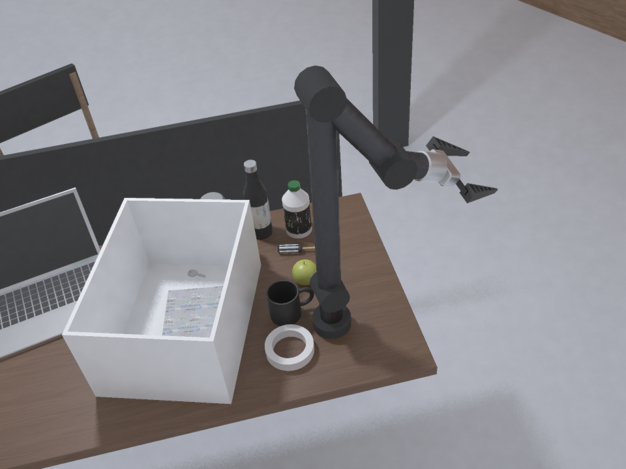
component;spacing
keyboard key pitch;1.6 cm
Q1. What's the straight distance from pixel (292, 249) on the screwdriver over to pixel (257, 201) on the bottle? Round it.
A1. 15 cm

